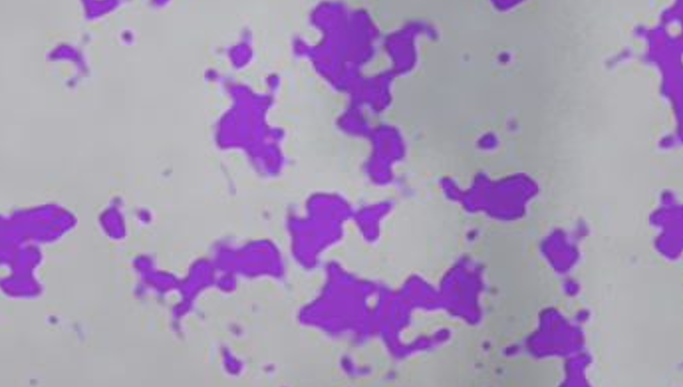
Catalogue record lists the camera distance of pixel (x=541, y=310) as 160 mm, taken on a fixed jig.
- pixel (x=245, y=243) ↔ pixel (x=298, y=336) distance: 18 mm
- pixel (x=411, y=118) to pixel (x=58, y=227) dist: 58 mm
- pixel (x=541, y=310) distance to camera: 160 mm
